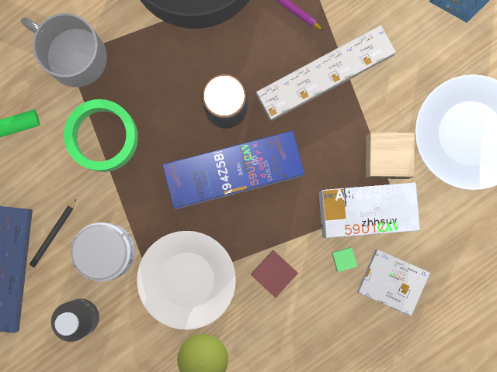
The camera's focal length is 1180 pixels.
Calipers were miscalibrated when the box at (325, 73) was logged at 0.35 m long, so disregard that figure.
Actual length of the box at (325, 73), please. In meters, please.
About 0.2 m.

